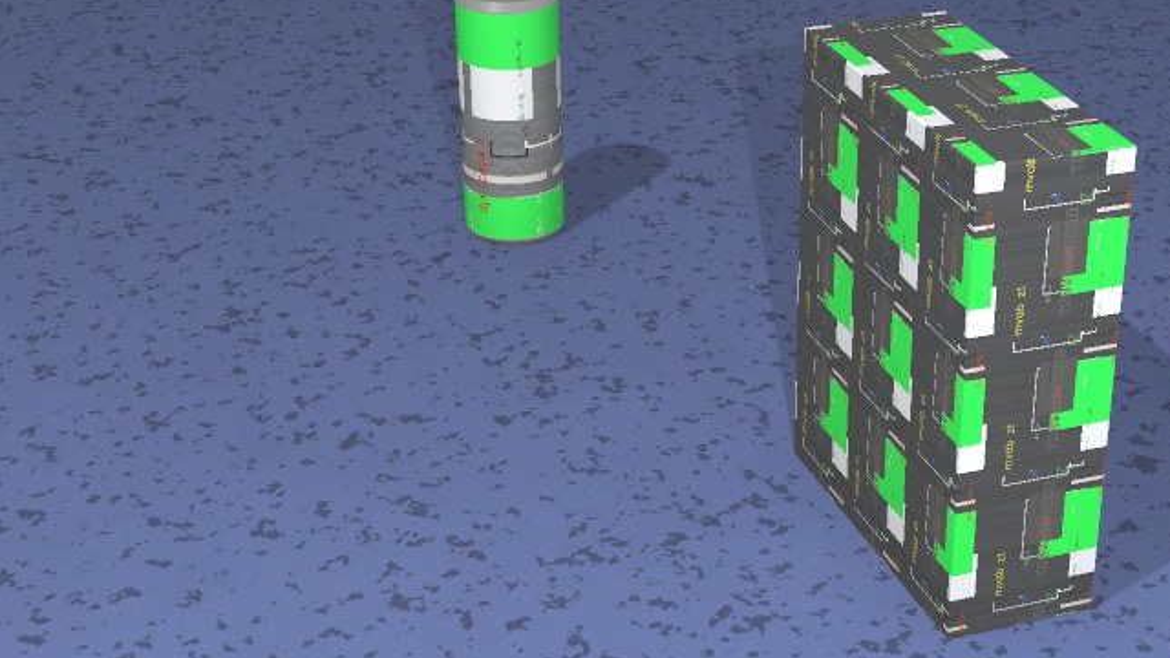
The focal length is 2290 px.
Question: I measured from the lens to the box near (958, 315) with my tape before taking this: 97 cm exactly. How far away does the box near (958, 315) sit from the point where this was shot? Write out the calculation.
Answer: Distance ≈ 97.0 cm (as stated)
Answer: 97.0 cm
